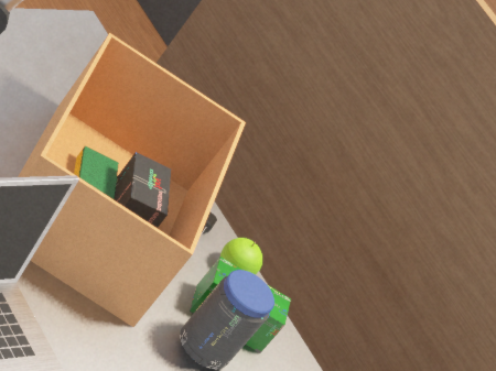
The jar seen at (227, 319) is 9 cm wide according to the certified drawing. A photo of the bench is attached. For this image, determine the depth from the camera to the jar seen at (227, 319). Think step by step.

Real size ~ 9.0 cm, as given
Edge pixels: (205, 300), (249, 338)
Size in the image = sqrt((249 - 205)**2 + (338 - 300)**2) = 58 px
Focal length ~ 1920 px
Distance = focal length * real size / size in the image = 1920 * 9.0 / 58 = 297.9 cm
